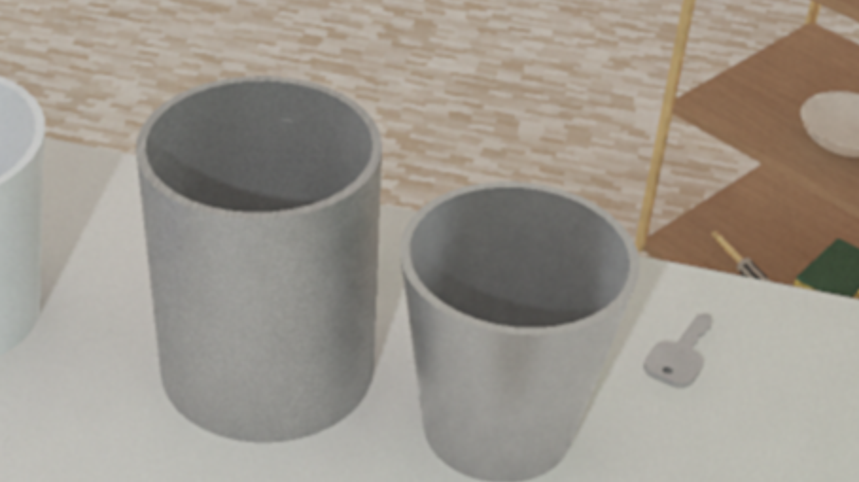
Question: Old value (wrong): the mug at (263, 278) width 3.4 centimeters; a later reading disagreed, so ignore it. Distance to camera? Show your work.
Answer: Physical span ≈ 7.4 cm
Opposite edges: (148, 258), (377, 258)
Span in the image = 377 - 148 = 229 px
Focal length ≈ 1400 px
Distance from the camera = focal length · physical span / span in the image = 1400 · 7.4 / 229 = 45.2 cm
